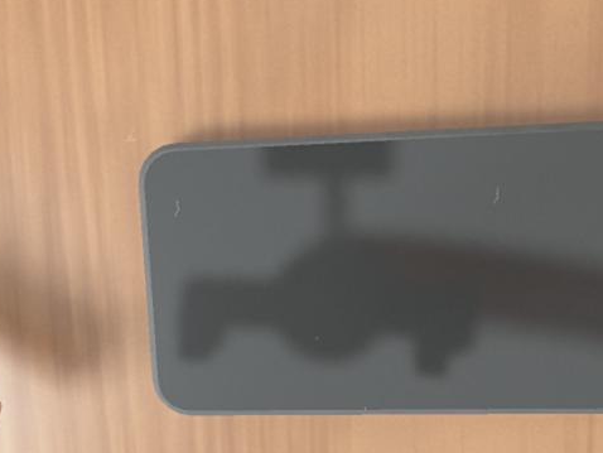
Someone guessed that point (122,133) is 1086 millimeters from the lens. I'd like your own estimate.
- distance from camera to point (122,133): 172 millimeters
